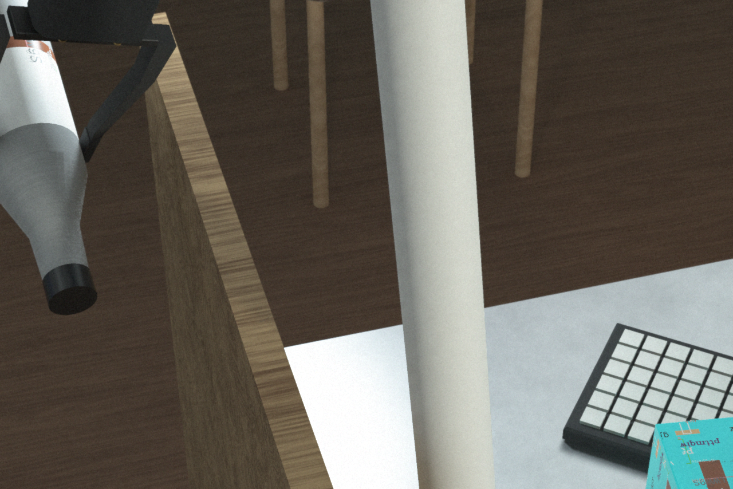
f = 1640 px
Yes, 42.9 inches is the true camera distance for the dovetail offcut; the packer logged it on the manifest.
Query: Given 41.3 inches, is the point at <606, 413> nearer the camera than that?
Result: no
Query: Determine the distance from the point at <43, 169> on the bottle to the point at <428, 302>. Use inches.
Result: 13.7 inches
